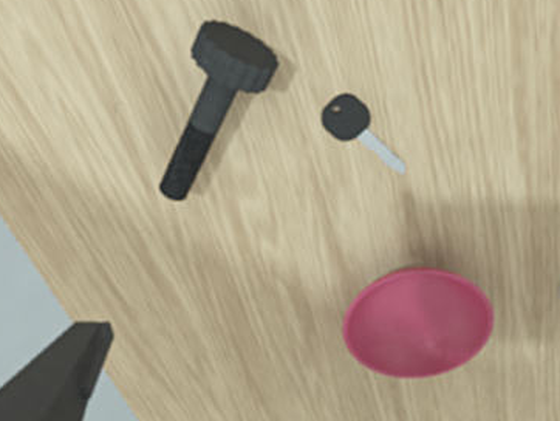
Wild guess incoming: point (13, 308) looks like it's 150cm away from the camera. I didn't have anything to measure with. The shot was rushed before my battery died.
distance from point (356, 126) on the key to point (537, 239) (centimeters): 13.6
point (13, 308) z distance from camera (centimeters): 142.7
